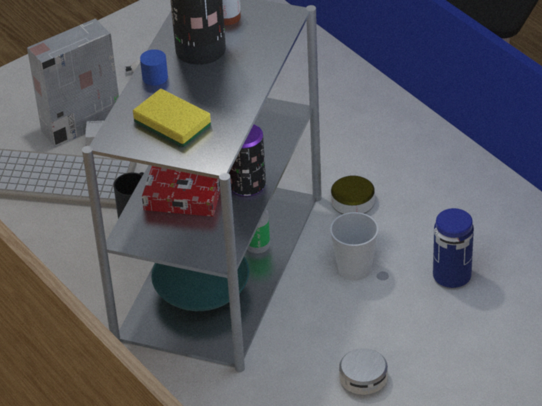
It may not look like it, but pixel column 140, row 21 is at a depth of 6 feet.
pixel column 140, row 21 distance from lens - 6 feet
